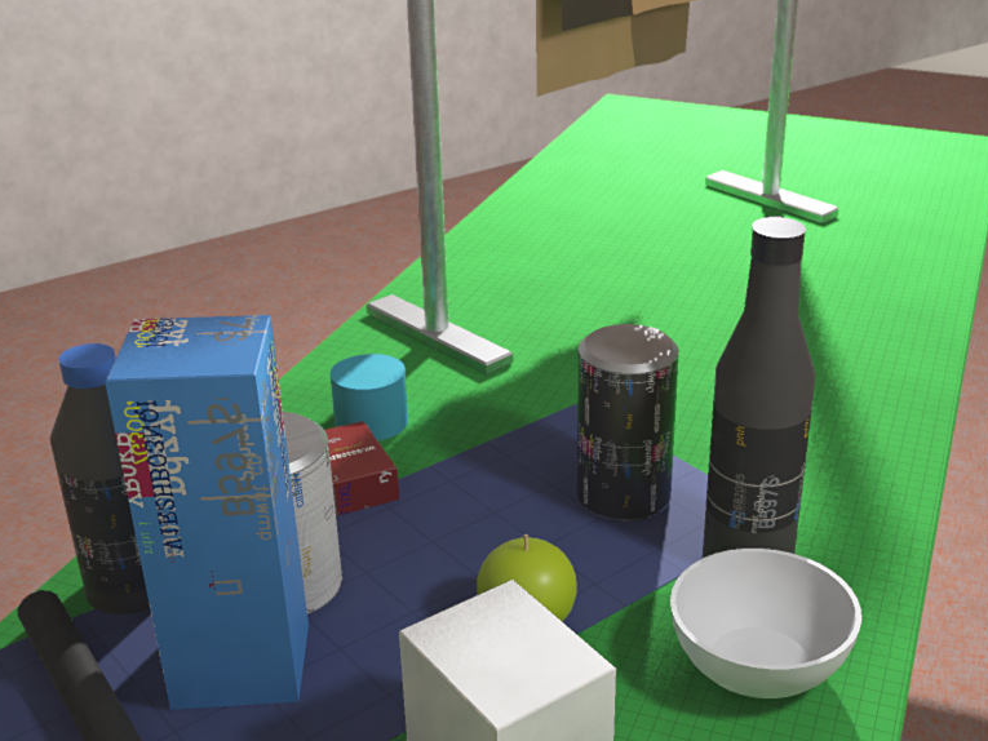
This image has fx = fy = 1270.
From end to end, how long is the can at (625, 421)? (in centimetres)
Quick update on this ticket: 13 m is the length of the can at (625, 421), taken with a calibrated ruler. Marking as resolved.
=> That 13 m doesn't fit this picture. I'd estimate 13.2 centimeters.
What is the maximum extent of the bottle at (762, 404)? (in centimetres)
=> 20.8 centimeters
